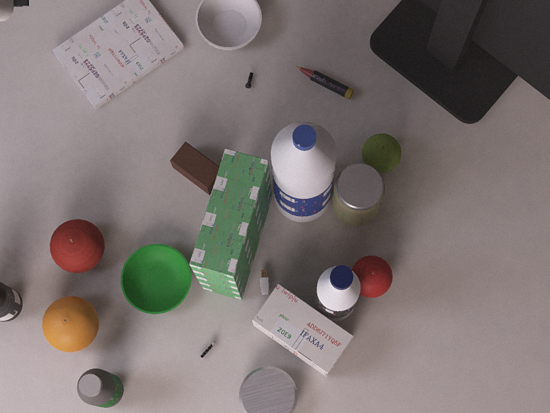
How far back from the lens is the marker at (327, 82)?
Somewhere near 1.65 metres.
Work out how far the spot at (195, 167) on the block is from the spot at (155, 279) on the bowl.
About 0.18 metres, straight-line.
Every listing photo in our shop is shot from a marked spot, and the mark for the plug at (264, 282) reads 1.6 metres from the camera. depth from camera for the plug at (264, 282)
You said it's 1.6 metres.
